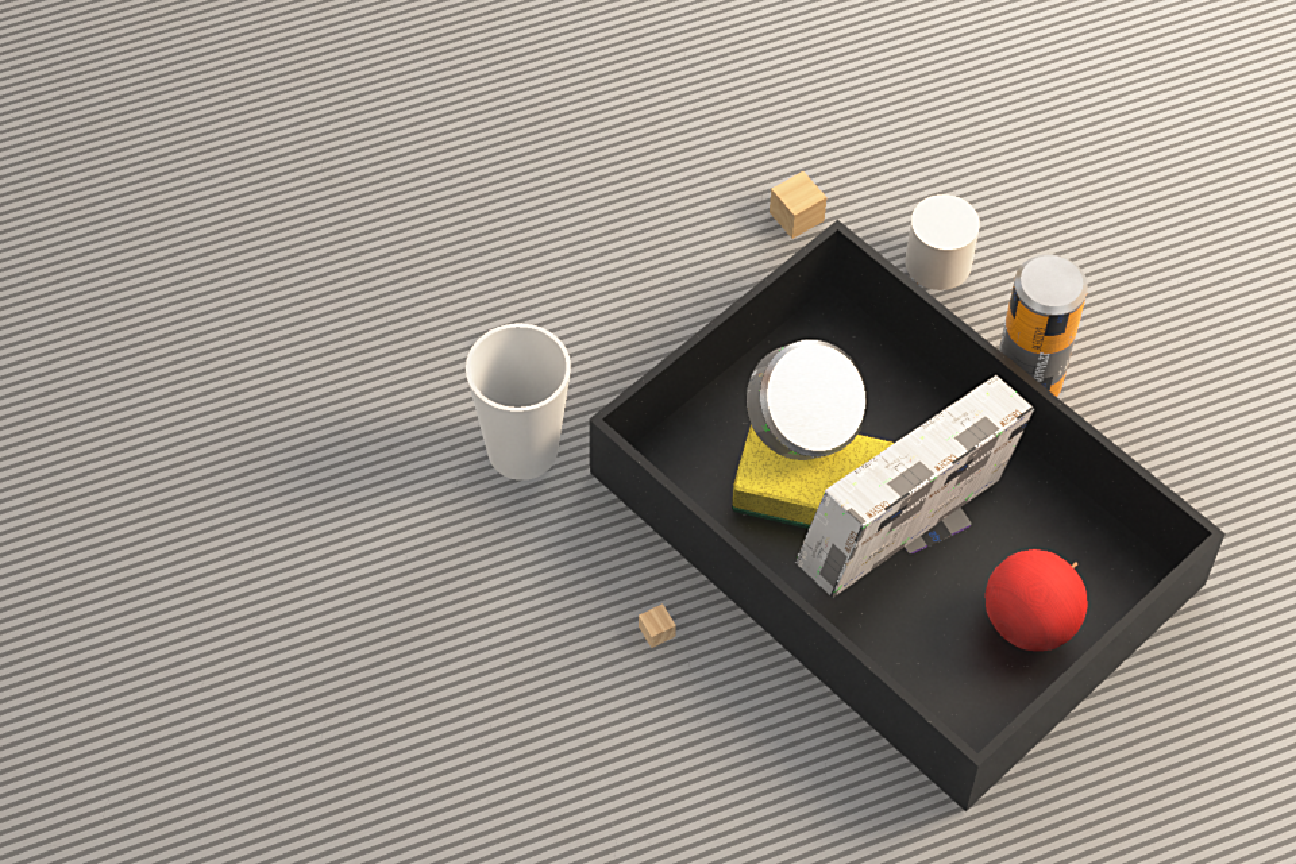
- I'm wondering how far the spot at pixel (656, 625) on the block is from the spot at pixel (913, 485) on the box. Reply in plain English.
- Straight-line distance, the spot at pixel (913, 485) on the box to the spot at pixel (656, 625) on the block: 0.21 metres.
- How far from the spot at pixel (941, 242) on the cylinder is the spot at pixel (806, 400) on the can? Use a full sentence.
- The distance from the spot at pixel (806, 400) on the can to the spot at pixel (941, 242) on the cylinder is 0.2 metres.
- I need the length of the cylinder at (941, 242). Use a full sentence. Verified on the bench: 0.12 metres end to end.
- Along its longest axis, the cylinder at (941, 242) measures 0.12 metres.
